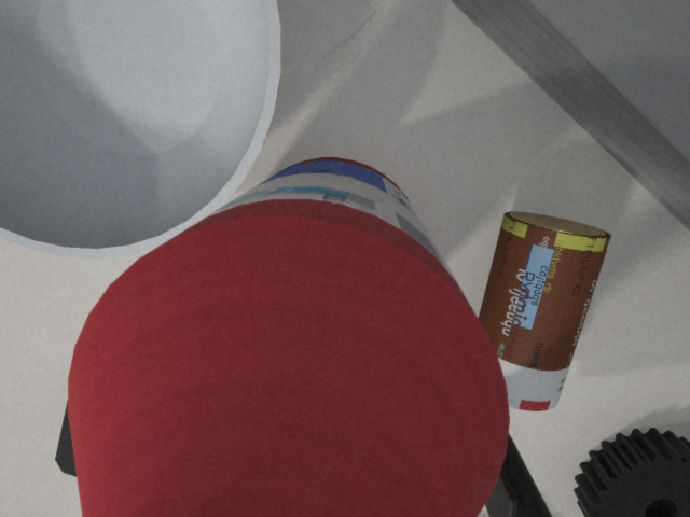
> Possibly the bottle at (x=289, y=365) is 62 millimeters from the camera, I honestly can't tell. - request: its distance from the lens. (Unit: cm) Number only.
5
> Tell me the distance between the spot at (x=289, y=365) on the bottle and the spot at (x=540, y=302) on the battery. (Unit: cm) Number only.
11.5
